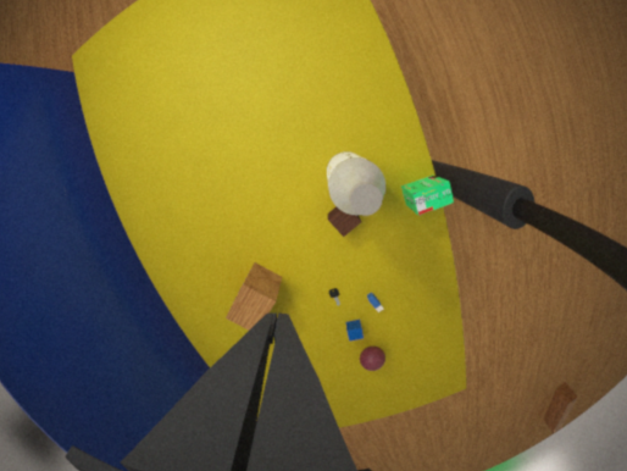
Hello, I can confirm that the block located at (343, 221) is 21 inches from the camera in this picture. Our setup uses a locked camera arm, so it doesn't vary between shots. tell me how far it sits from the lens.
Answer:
21 inches
